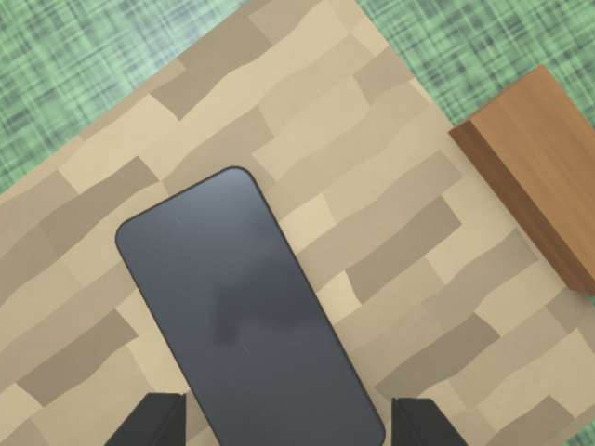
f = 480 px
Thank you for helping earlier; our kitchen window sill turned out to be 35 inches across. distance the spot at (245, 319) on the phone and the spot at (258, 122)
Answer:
Roughly 3.9 inches
